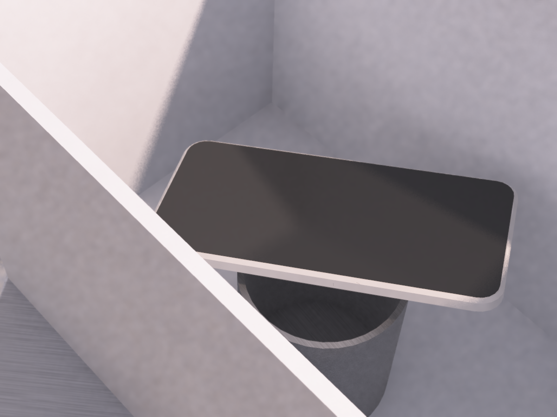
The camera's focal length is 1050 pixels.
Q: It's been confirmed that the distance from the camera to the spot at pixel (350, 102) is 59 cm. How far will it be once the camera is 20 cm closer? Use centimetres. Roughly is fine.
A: 39 cm
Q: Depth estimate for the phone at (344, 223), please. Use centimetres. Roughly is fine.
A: 47 cm
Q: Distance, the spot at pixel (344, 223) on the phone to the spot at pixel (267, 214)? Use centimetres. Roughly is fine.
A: 4 cm
